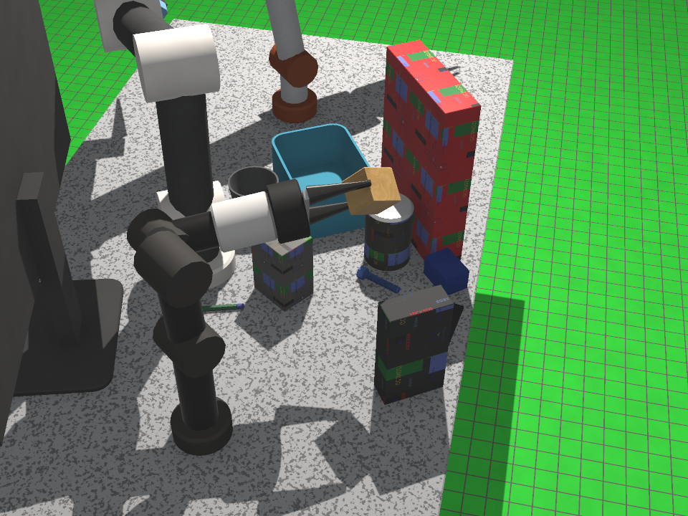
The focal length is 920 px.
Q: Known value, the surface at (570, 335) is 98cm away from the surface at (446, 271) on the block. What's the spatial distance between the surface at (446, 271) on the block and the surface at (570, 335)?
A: 98cm
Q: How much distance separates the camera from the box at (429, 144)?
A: approximately 133.7cm
